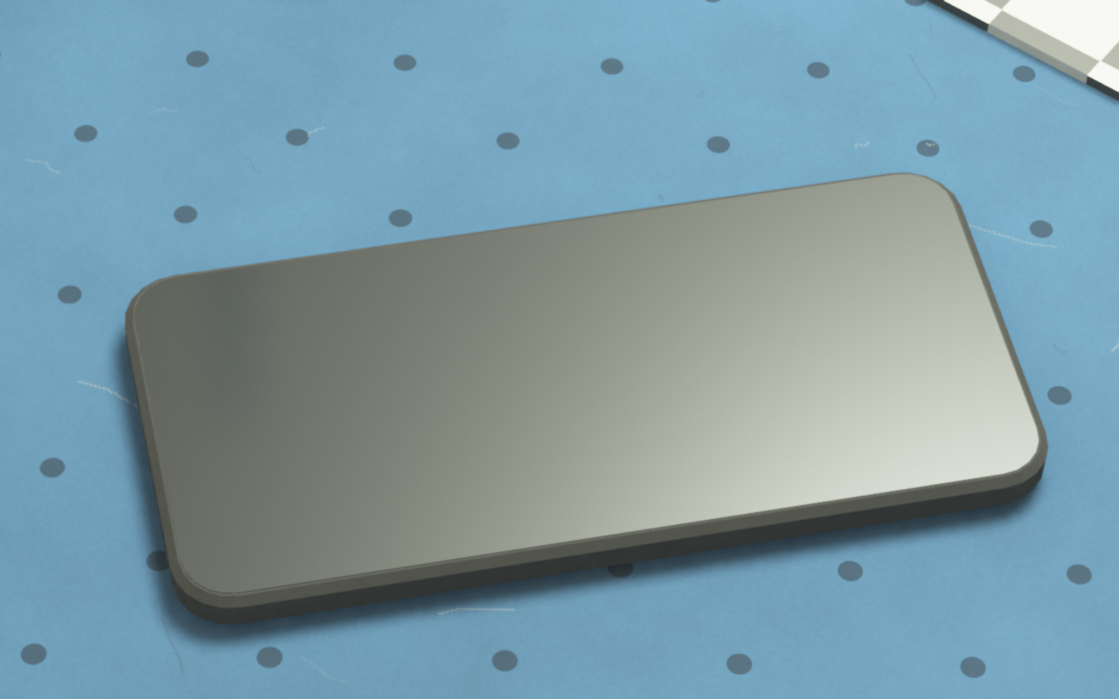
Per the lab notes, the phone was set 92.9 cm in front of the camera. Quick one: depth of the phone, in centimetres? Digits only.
92.9
